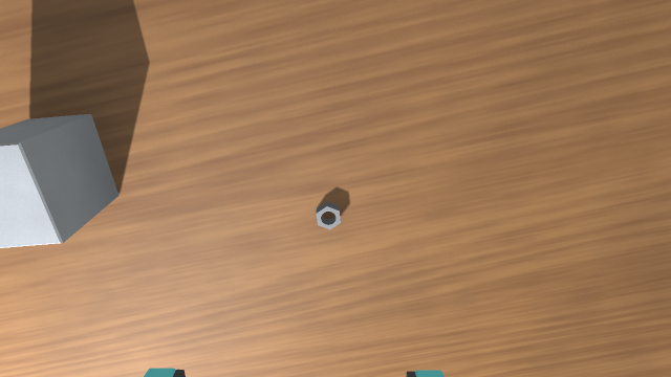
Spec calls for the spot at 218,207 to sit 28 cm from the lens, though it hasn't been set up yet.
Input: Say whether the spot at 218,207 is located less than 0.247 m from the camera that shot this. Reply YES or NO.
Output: YES
